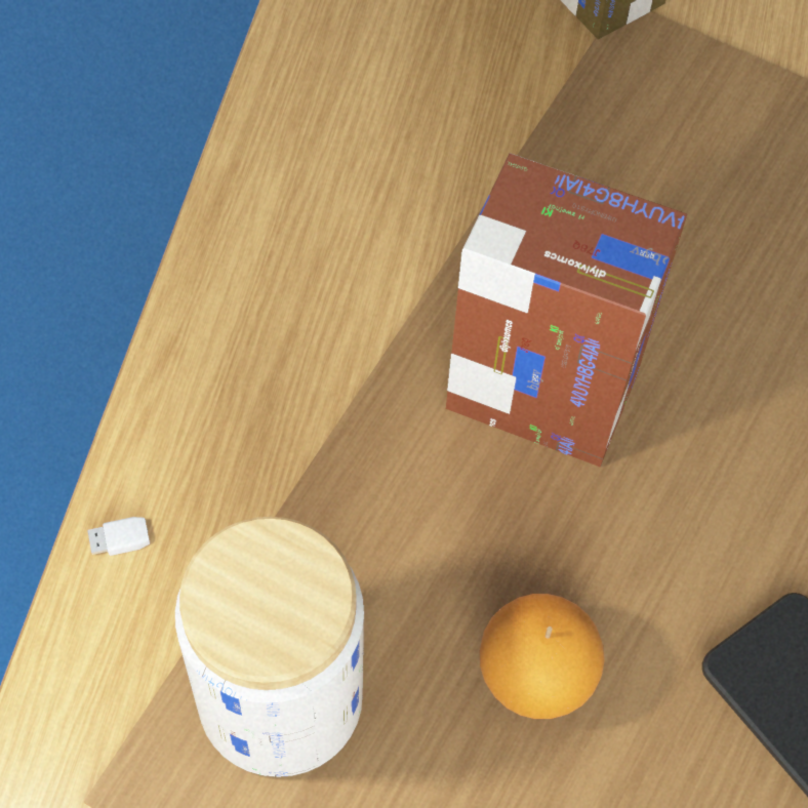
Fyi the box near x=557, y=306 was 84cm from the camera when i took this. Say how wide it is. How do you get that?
Distance from the camera = 84.0 cm (from the question)
Opposite edges: (459, 277), (647, 341)
Apparent size = sqrt((647 - 459)^2 + (341 - 277)^2) = 199 px
Focal length: about 1620 px
Physical size = distance from the camera * apparent size / focal length = 84.0 * 199 / 1620 = 10.3 cm
